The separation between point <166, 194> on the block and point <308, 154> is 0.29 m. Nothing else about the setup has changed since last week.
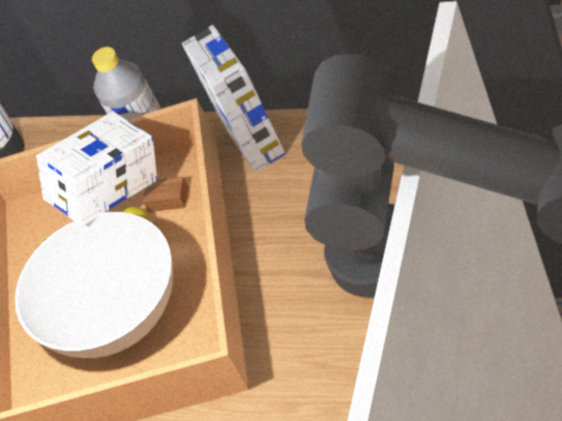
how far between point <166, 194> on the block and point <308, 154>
Straight line: 0.29 m.

